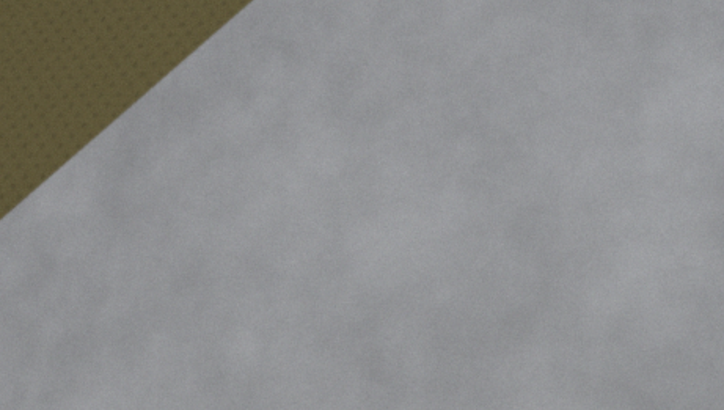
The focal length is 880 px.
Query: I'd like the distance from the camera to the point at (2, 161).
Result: around 1449 mm
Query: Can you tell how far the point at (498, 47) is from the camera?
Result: around 412 mm
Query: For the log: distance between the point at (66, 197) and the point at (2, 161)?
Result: around 1049 mm
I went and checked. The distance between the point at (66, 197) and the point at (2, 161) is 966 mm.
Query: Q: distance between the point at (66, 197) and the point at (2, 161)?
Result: 966 mm
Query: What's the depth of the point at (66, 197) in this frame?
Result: around 444 mm
